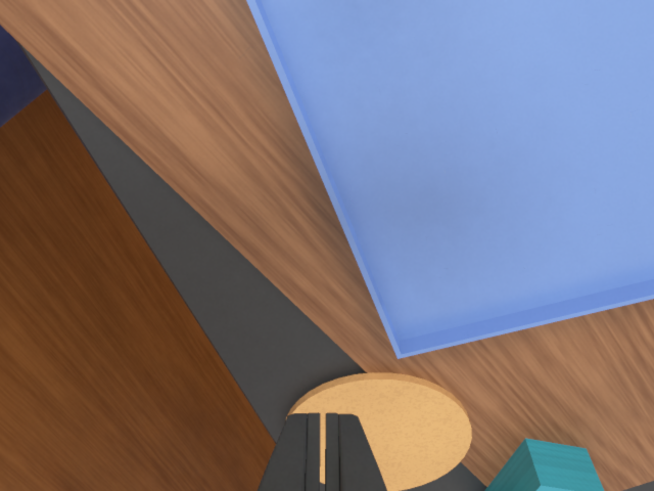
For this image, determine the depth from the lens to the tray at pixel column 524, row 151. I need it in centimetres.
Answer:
18.4 cm
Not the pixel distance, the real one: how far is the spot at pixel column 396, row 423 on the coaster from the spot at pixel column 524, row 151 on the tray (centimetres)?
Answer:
15.2 cm
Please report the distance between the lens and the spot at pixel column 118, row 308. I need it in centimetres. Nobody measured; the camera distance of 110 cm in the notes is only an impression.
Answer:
76.4 cm
